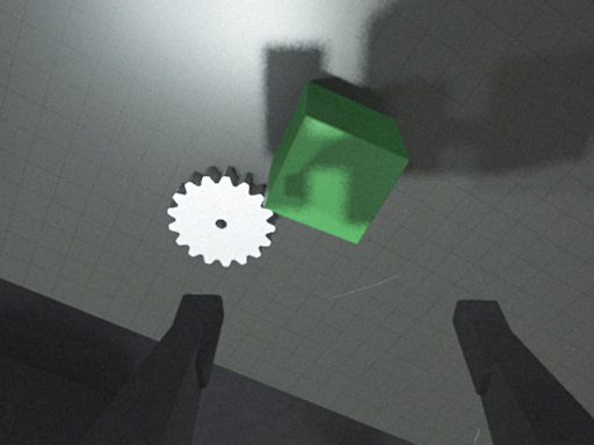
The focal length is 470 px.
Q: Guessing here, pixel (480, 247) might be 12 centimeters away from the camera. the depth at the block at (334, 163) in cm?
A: 17 centimeters
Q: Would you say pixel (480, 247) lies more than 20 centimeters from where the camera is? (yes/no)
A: Yes
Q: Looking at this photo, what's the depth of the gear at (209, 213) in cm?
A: 22 centimeters
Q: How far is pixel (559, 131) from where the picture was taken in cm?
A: 21 centimeters
